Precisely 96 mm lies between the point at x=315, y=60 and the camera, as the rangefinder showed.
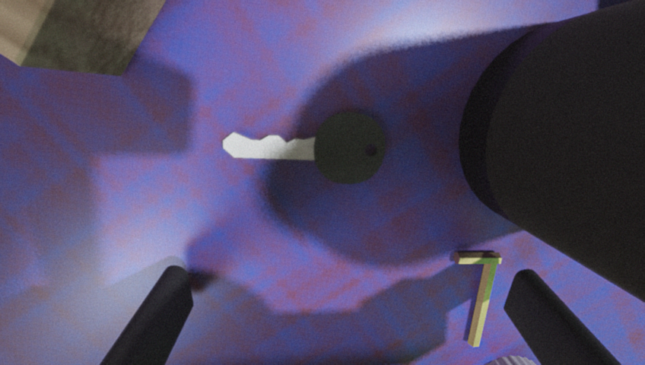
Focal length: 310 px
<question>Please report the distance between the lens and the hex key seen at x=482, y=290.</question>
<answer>121 mm</answer>
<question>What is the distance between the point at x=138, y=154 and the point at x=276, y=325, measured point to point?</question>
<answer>81 mm</answer>
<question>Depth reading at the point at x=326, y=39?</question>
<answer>95 mm</answer>
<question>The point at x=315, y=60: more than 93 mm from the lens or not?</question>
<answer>yep</answer>
